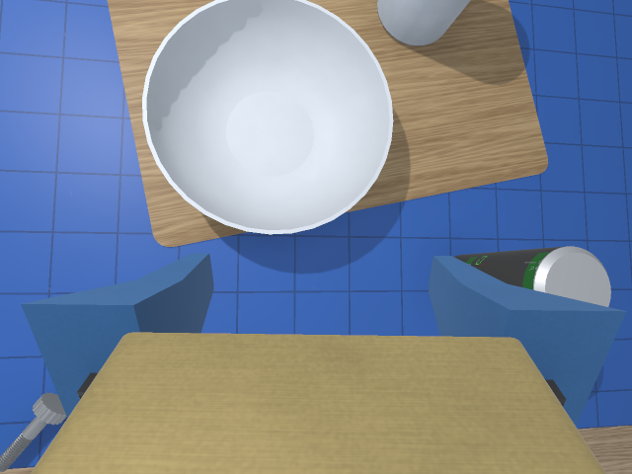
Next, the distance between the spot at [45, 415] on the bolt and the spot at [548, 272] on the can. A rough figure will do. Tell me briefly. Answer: Roughly 35 centimeters in a straight line.
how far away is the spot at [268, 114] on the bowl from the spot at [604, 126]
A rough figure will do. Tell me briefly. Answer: 35 centimeters or so.
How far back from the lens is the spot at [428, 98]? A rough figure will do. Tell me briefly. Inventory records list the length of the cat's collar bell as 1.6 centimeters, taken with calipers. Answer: 38 centimeters, roughly.
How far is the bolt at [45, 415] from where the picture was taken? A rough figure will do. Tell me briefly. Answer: Roughly 28 centimeters from the viewpoint.
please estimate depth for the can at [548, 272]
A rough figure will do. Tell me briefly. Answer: I'd say 23 centimeters.
